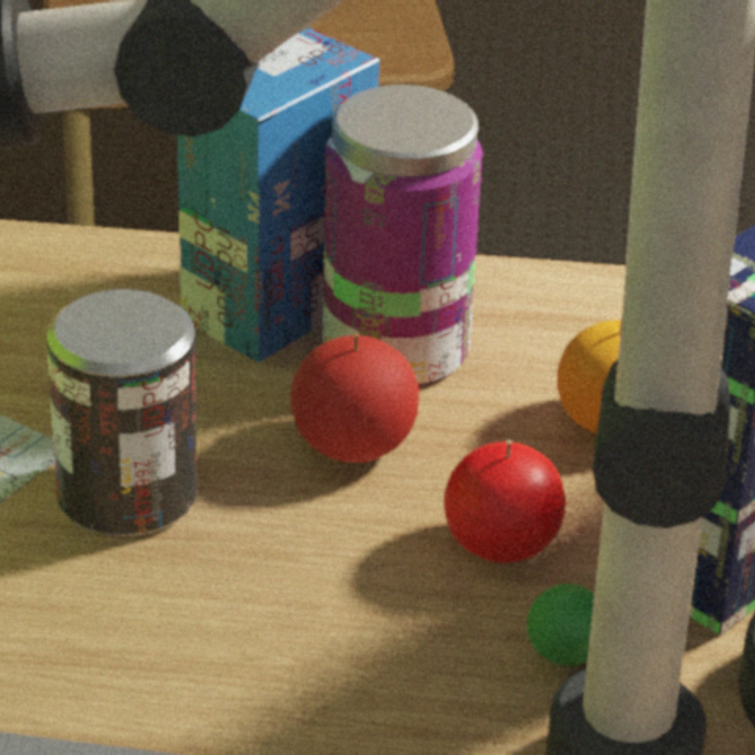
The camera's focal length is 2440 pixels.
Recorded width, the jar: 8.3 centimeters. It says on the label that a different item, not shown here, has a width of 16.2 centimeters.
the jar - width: 8.3 centimeters
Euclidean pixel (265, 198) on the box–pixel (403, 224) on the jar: 8.1 centimeters
